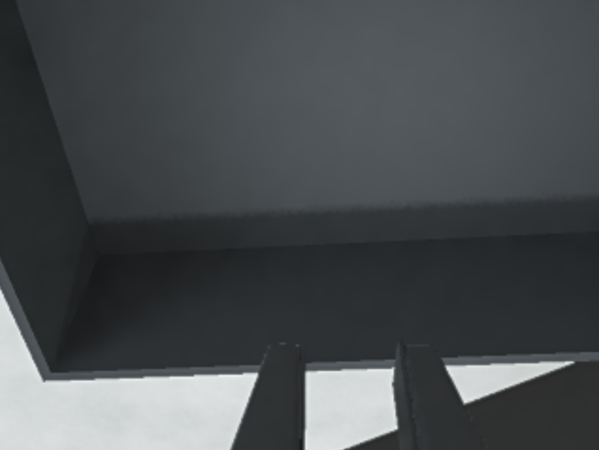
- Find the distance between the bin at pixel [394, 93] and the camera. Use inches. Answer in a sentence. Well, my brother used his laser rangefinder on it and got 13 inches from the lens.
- Along the camera's viewing axis, the bin at pixel [394, 93] is 13 inches out.
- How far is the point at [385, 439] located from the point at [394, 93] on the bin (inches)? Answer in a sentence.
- Going straight from the point at [394, 93] on the bin to the point at [385, 439] covers 27.1 inches.
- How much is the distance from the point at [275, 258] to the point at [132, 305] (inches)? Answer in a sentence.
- The straight-line distance between the point at [275, 258] and the point at [132, 305] is 3.1 inches.
